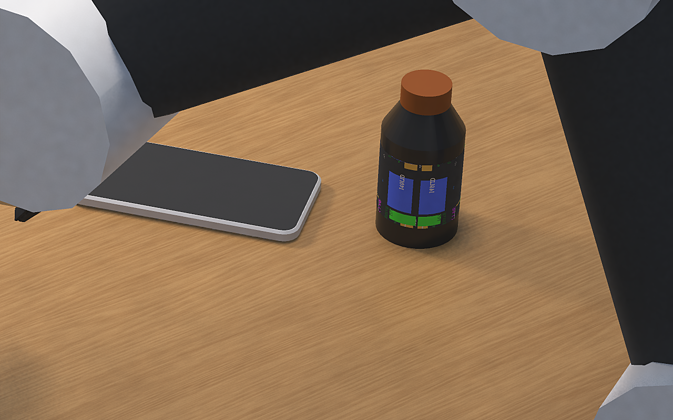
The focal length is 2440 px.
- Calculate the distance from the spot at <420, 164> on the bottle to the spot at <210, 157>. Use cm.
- Estimated: 15.8 centimetres.
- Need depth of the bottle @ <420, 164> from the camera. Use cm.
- It's roughly 142.6 centimetres from the lens.
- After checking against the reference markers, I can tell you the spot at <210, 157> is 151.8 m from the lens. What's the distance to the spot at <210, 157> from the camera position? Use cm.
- I think there's been a mix-up: it looks like 151.8 centimetres, not 151.8 m.
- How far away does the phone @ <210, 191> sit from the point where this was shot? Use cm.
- The camera is 148.7 centimetres from the phone @ <210, 191>.
